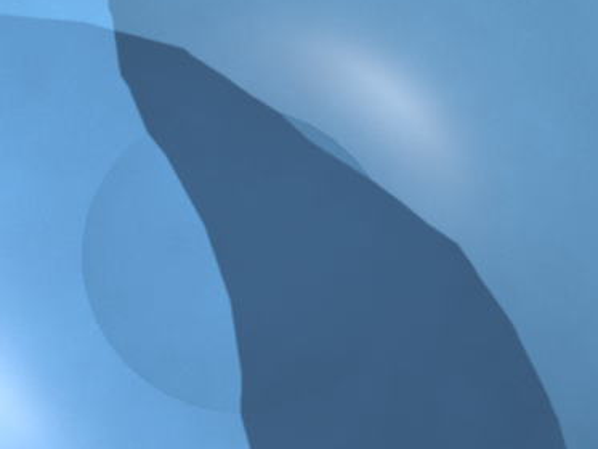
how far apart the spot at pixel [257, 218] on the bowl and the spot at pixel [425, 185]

40 mm

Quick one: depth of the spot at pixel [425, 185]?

199 mm

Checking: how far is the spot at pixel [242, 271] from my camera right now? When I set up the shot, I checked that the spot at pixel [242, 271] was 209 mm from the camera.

209 mm

